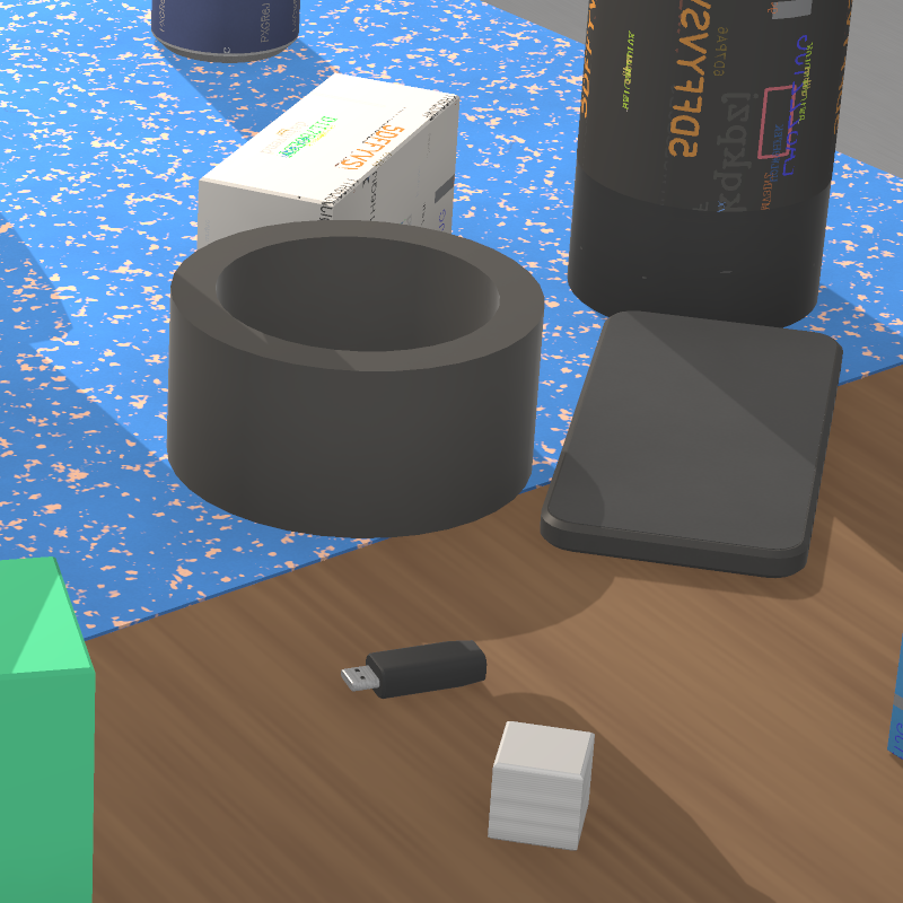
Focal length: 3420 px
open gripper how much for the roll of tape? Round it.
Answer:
10 cm
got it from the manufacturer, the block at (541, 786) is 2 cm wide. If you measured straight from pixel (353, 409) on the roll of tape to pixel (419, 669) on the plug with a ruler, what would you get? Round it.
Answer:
8 cm
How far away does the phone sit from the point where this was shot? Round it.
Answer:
87 cm
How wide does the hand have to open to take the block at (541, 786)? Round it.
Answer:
2 cm
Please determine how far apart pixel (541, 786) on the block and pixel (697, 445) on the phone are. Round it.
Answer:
18 cm
